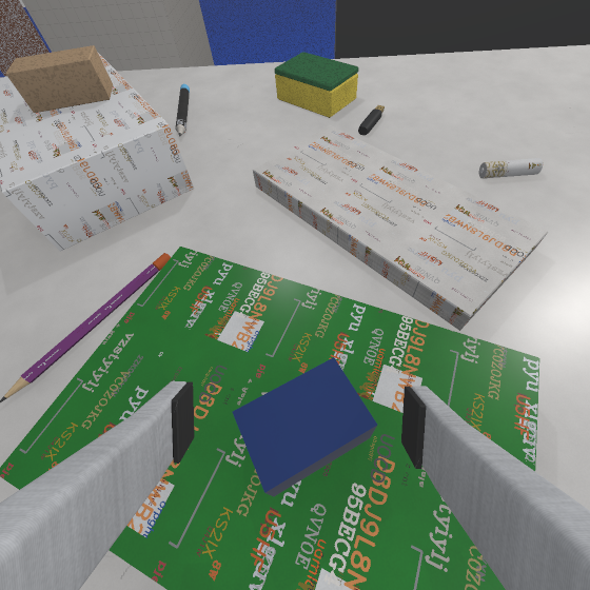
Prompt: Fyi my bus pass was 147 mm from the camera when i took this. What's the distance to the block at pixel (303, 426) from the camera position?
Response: Relative to the camera, the block at pixel (303, 426) sits at a depth of 140 mm.

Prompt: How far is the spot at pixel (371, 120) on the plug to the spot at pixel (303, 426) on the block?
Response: The Euclidean distance from the spot at pixel (371, 120) on the plug to the spot at pixel (303, 426) on the block measures 342 mm.

